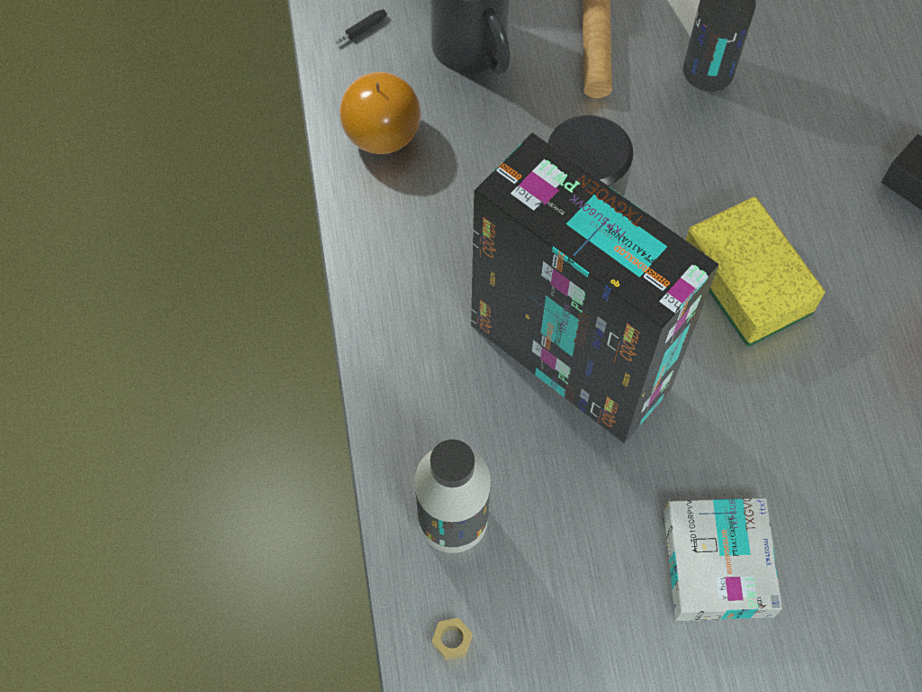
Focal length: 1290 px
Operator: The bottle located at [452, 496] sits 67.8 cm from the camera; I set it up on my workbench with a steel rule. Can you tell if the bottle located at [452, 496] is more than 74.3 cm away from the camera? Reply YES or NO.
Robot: NO
